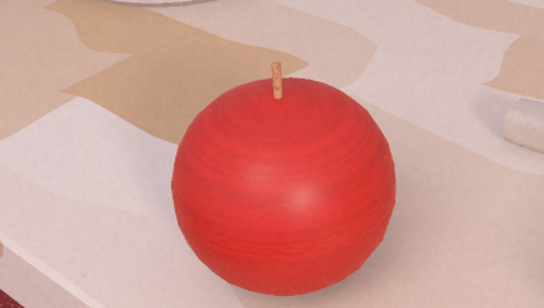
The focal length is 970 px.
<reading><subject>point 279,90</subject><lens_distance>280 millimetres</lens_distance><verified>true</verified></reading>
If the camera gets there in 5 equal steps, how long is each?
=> 56 millimetres
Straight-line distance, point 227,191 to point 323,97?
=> 41 millimetres
